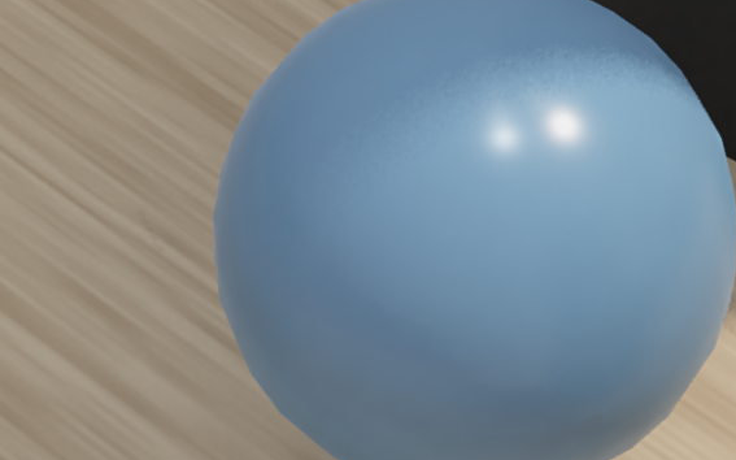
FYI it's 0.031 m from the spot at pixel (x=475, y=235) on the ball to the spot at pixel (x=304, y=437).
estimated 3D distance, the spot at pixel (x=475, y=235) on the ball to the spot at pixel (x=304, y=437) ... 0.031 m
